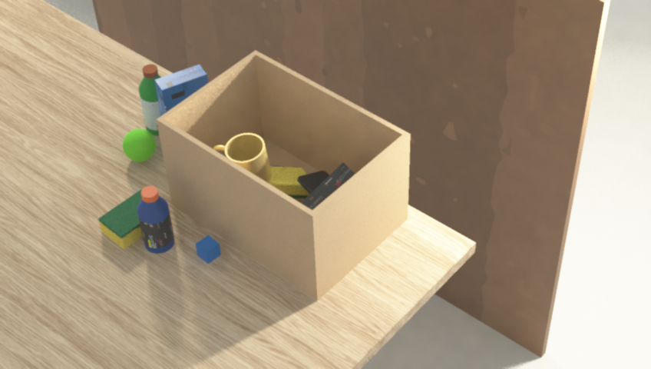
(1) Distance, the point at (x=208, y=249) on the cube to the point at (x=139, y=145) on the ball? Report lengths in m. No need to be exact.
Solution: 0.3
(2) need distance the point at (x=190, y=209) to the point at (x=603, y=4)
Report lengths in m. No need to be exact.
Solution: 0.9
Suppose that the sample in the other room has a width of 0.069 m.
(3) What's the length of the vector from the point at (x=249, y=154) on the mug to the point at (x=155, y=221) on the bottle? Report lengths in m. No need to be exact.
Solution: 0.2
